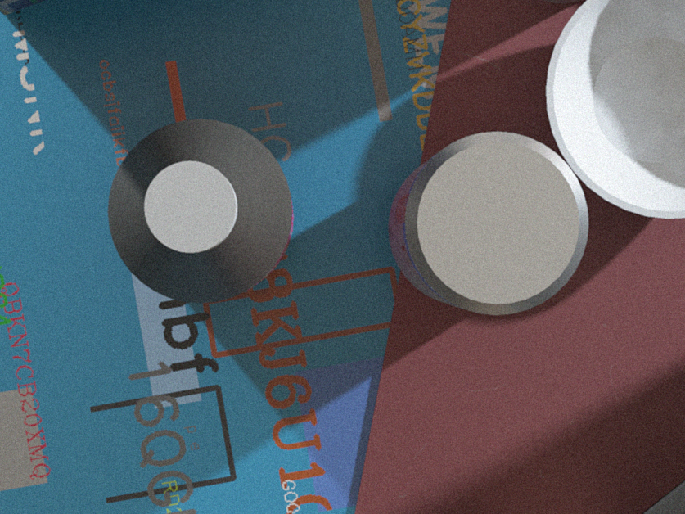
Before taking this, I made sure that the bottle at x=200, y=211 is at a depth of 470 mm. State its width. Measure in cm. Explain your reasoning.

Distance from the camera = 47.0 cm, as given
Edge pixels: (117, 249), (283, 172)
Span in pixels = √((283 − 117)² + (249 − 172)²) = 183 px
Focal length ≈ 1660 px
Real span = distance from the camera × span in pixels ÷ focal length = 47.0 × 183 ÷ 1660 = 5.2 cm
